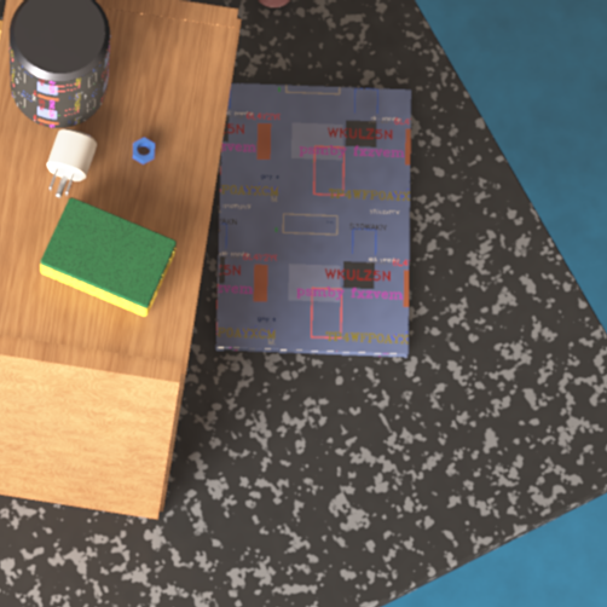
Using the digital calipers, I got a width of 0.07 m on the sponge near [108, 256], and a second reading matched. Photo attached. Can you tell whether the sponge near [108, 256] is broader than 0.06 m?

Yes

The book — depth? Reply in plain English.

The book sits 3.37 m from the camera.

